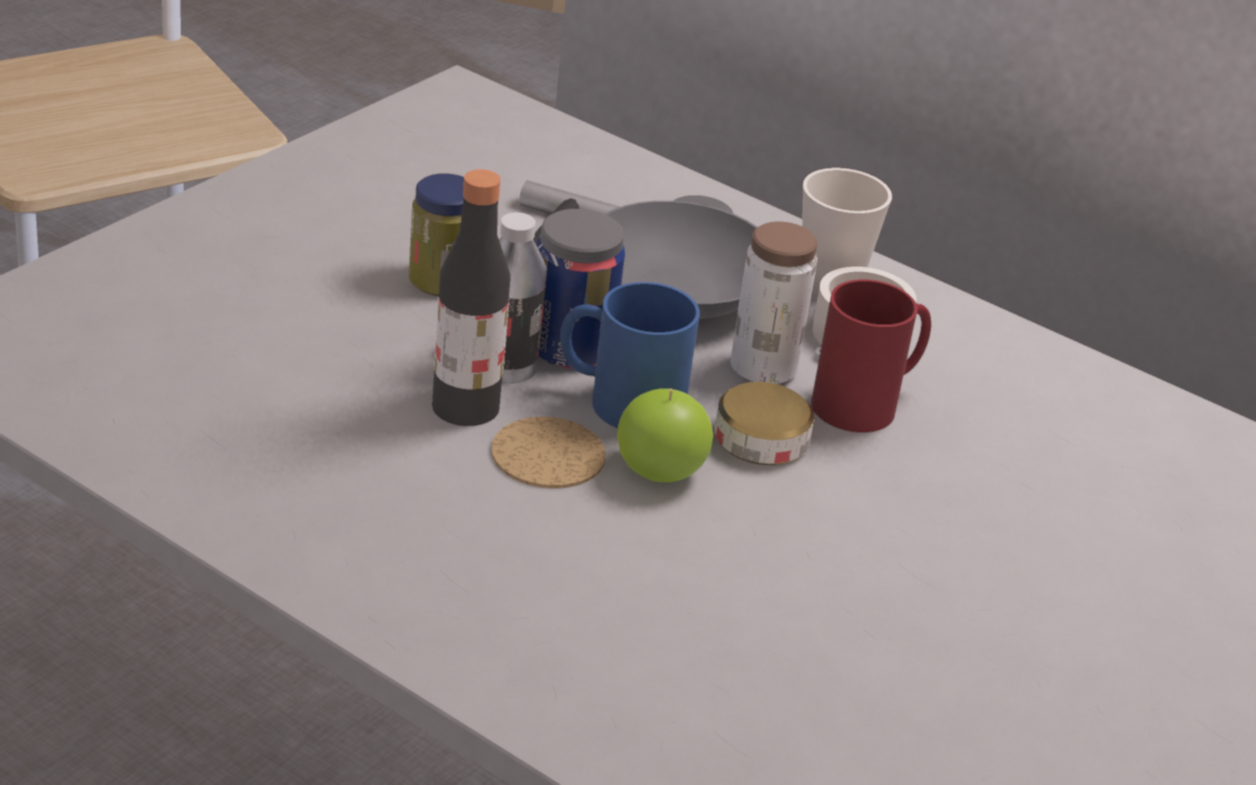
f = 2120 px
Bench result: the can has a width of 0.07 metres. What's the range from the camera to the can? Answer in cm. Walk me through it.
True size = 7.0 cm (your figure)
Edges: (716, 415), (811, 431)
Size in the image = sqrt((811 - 716)**2 + (431 - 415)**2) = 96 px
Distance from the camera = focal length * true size / size in the image = 2120 * 7.0 / 96 = 154.6 cm
